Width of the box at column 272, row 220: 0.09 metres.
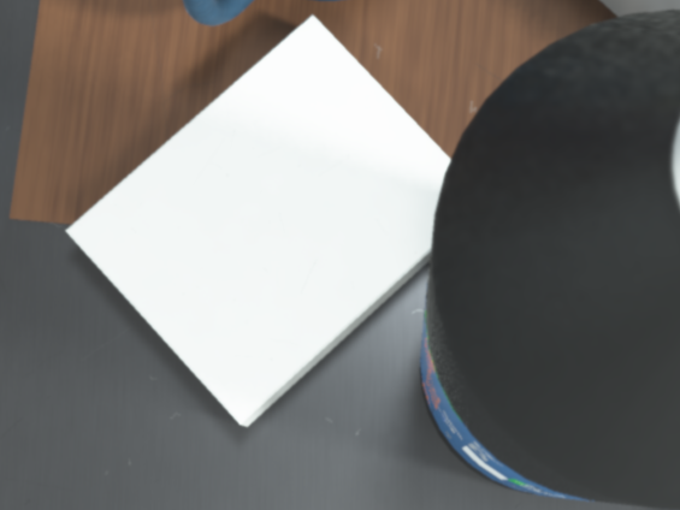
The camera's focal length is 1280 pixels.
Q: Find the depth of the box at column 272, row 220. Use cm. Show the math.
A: Physical size ≈ 9.0 cm, as given
Opposite edges: (156, 329), (401, 108)
Size in the image = sqrt((401 - 156)^2 + (329 - 108)^2) = 330 px
Depth = focal length * physical size / size in the image = 1280 * 9.0 / 330 = 34.9 cm
